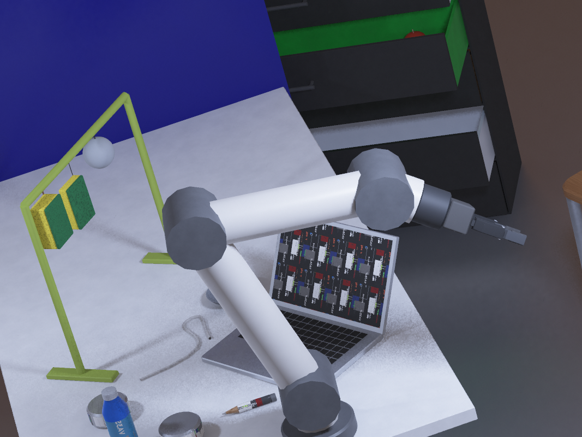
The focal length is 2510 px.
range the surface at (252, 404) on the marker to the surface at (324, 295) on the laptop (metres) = 0.33
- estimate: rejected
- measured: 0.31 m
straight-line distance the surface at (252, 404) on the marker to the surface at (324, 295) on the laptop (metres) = 0.31
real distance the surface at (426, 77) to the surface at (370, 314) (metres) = 1.24
